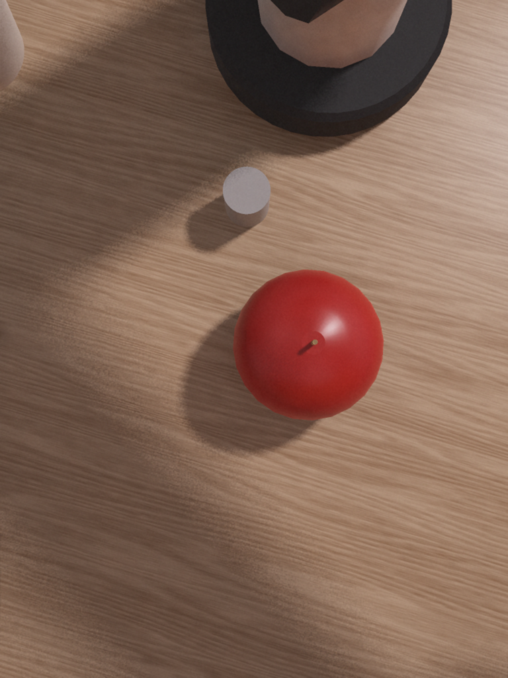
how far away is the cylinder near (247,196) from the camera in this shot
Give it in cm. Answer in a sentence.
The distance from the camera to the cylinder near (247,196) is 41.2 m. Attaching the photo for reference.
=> That 41.2 m doesn't fit this picture. I'd estimate 41.2cm.
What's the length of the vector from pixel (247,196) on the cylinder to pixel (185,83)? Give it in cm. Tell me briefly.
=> Just about 9.7cm.
